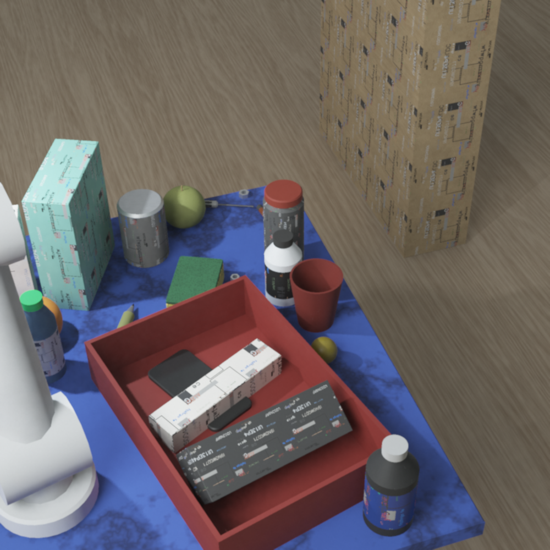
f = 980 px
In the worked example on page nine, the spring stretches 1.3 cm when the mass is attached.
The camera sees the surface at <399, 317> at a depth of 260.3 cm.
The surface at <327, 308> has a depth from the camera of 144.1 cm.
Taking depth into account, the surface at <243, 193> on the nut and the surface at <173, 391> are 48.1 cm apart.
